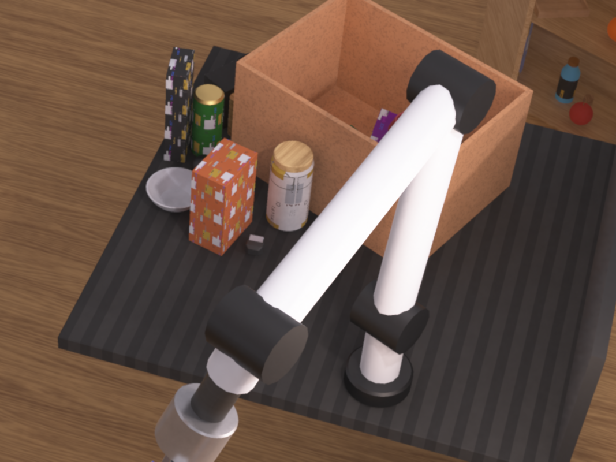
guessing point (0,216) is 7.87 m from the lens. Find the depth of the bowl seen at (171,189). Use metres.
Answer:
2.6 m.
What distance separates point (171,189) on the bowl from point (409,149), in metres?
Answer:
0.81 m.
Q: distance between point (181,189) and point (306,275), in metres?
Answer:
0.89 m.
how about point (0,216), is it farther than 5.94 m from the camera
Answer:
No.
